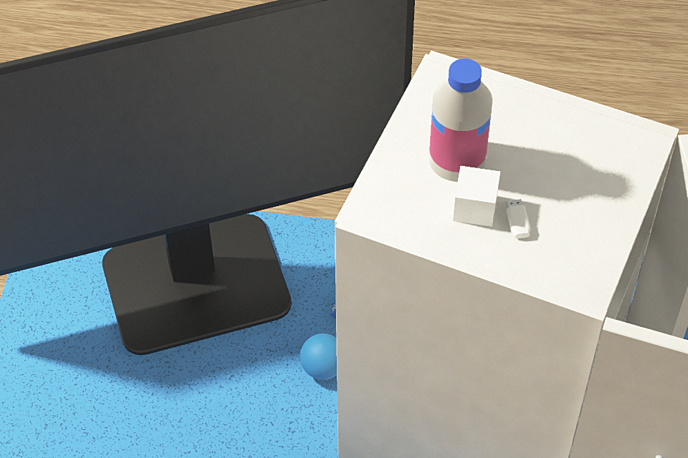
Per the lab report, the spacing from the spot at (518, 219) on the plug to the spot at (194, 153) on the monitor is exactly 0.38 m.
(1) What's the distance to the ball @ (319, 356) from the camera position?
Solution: 1.47 m
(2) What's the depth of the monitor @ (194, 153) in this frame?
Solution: 1.4 m
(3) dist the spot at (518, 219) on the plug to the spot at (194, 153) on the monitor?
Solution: 0.38 m
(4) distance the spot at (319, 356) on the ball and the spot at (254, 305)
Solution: 0.11 m
